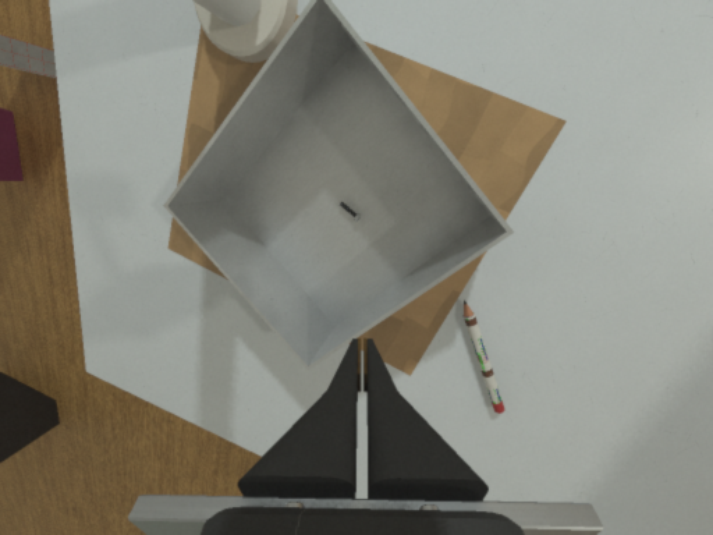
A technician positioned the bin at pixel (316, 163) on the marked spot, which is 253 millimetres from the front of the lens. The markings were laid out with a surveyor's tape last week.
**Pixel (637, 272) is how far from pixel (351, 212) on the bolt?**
215 millimetres

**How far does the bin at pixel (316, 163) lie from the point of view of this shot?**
253 millimetres

